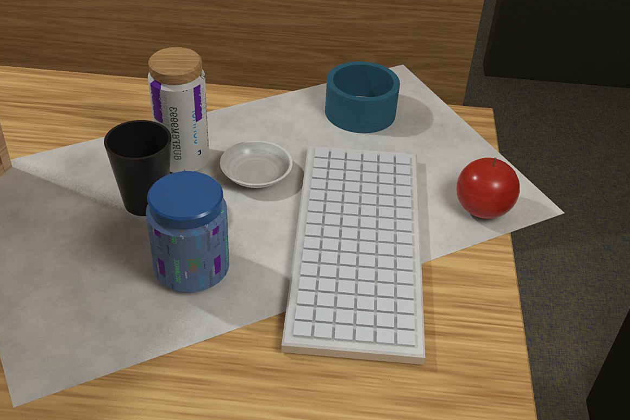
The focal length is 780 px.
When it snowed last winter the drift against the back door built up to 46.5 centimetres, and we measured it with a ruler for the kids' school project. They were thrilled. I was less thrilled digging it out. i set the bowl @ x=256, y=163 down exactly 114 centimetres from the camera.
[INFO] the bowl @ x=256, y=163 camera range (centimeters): 114
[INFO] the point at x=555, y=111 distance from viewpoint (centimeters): 269.9
